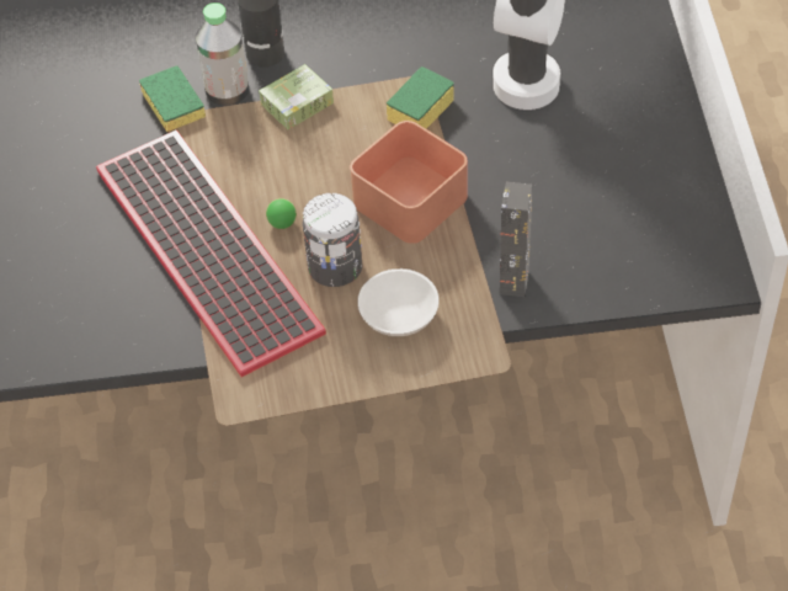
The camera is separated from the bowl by 2.34 meters.
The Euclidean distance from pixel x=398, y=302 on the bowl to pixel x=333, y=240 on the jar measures 0.13 meters.
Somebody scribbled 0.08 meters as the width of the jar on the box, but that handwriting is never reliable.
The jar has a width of 0.07 meters.
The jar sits 2.27 meters from the camera.
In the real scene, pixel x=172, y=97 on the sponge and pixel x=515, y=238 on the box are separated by 0.62 meters, point to point.
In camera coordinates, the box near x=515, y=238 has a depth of 2.25 meters.
